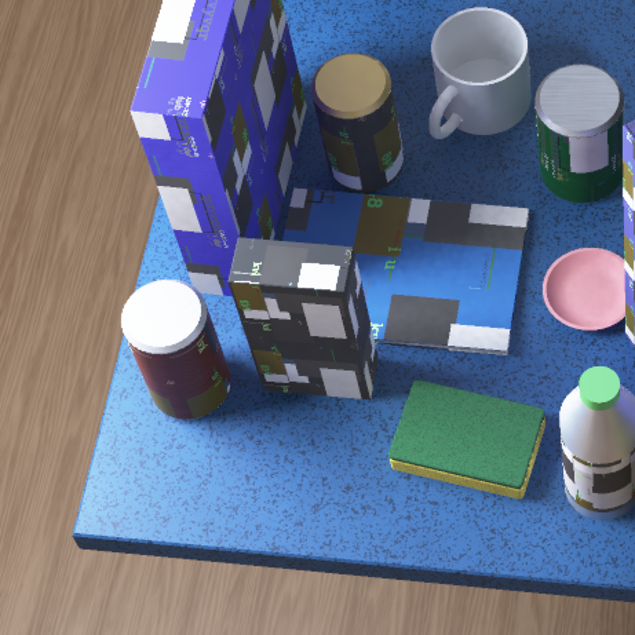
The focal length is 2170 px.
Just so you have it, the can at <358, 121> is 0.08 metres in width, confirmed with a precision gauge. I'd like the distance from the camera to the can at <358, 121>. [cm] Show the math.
True span ≈ 8.0 cm (from the question)
Edges: (320, 130), (396, 115)
Apparent span = √((396 - 320)² + (130 - 115)²) = 77 px
Depth = focal length × true span / apparent span = 2170 × 8.0 / 77 = 225.5 cm
